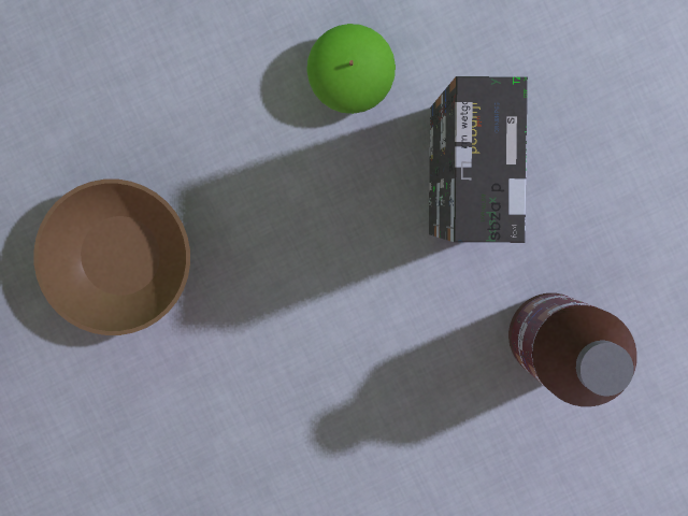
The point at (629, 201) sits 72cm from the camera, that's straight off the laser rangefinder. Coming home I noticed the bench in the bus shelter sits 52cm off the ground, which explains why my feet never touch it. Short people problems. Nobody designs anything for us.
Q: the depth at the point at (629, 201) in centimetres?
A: 72cm
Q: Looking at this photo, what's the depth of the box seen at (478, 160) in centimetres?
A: 55.1cm
